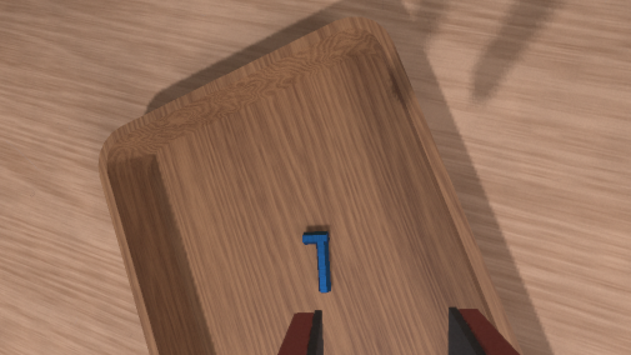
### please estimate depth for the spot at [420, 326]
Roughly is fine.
20 centimeters

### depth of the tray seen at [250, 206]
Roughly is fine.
24 centimeters

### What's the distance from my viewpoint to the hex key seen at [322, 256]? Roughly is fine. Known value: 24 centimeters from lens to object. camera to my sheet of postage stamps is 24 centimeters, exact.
24 centimeters

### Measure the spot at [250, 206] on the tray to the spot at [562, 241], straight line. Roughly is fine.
22 centimeters

